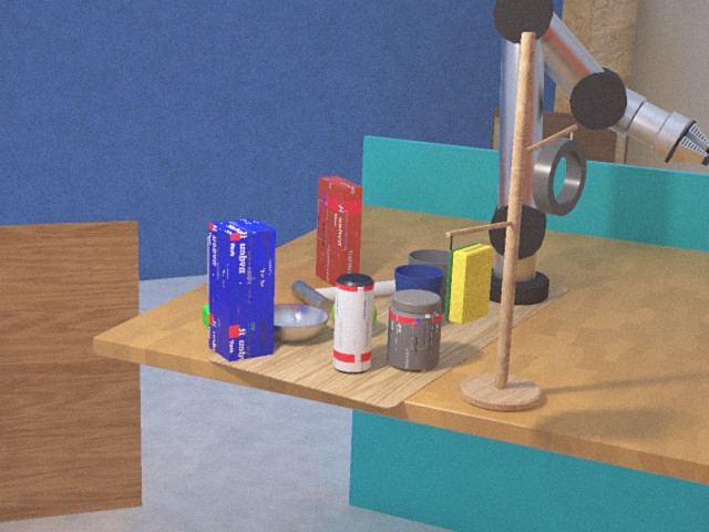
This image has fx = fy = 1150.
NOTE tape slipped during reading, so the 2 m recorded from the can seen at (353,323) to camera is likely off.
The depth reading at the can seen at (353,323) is 1.58 m.
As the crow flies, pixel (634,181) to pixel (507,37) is 0.65 m.
